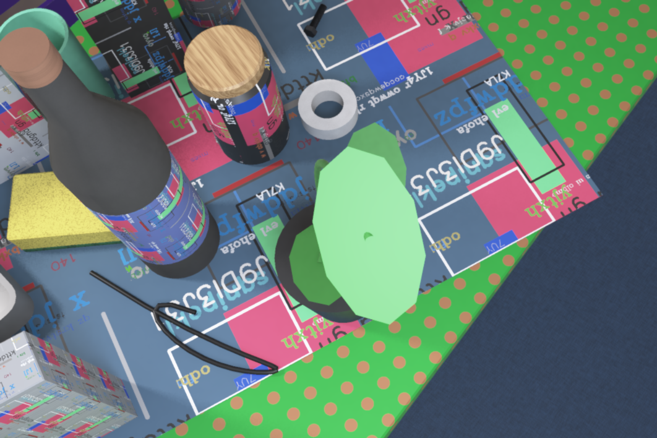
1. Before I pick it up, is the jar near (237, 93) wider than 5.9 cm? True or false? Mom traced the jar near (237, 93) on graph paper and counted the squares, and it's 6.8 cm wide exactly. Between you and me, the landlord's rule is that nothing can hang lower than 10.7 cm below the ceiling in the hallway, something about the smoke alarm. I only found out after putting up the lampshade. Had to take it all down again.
True
